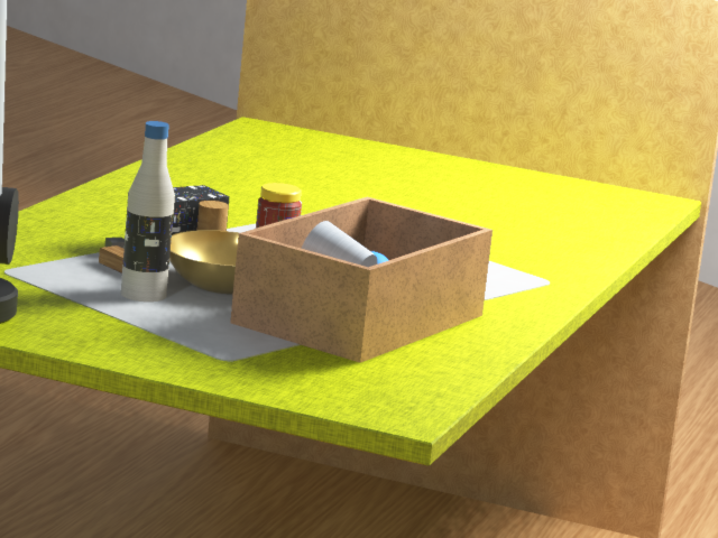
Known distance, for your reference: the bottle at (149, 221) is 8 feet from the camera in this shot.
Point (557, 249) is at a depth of 9 feet.
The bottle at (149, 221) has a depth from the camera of 8 feet.
